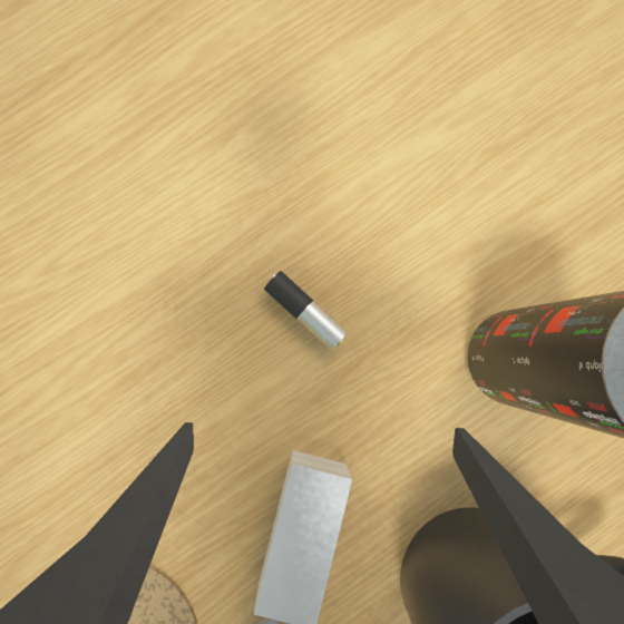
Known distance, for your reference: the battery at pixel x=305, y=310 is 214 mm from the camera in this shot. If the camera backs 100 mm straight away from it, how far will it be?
That would be 314 mm.
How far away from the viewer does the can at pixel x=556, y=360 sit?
The camera is 145 mm from the can at pixel x=556, y=360.
